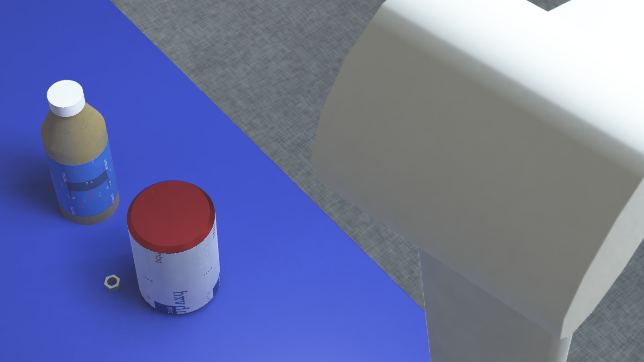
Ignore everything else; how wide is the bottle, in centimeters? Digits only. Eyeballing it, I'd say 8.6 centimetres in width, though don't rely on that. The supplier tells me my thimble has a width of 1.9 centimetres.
5.5

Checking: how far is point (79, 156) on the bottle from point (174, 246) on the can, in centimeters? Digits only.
12.9

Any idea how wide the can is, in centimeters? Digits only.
7.1

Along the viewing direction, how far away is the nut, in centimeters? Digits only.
108

